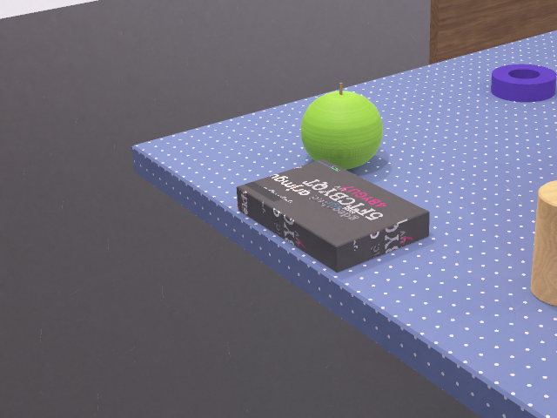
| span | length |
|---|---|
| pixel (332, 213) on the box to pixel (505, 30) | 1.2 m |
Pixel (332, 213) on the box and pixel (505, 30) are 1.2 m apart.
